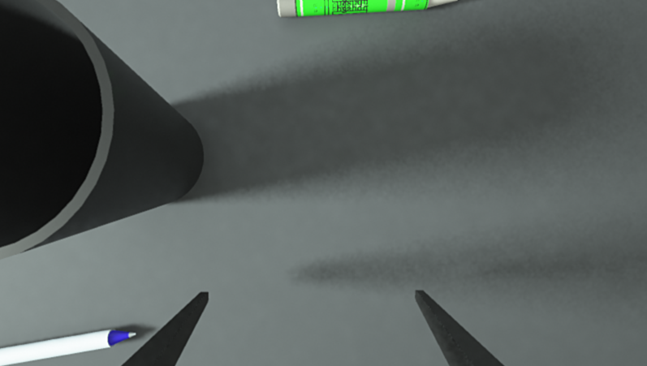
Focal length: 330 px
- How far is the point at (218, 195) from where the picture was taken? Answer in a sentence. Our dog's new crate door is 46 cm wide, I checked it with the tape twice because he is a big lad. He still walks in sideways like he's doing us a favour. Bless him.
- It's roughly 18.6 cm from the lens.
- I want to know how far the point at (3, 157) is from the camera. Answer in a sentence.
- It's roughly 12.8 cm from the lens.
